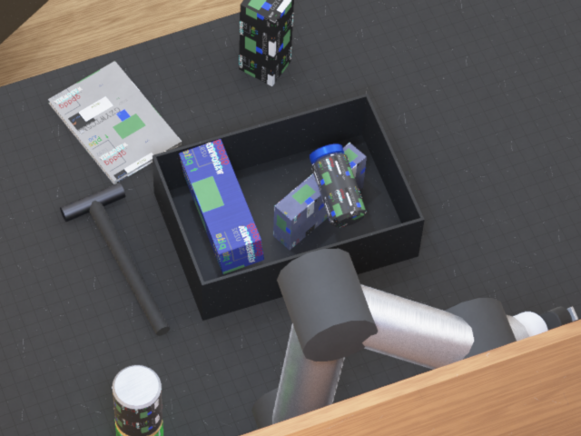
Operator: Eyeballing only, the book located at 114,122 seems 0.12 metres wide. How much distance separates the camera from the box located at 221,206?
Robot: 3.54 metres
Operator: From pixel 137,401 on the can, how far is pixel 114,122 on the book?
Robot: 0.67 metres
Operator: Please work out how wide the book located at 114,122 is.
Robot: 0.14 metres
